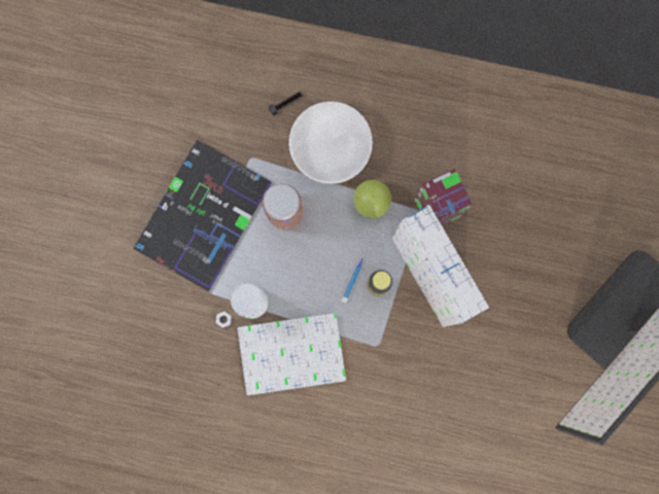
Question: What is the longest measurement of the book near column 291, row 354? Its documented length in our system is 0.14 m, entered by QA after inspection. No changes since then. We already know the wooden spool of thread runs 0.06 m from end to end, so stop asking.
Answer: 0.14 m end to end.

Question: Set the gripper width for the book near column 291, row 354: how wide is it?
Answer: 0.1 m

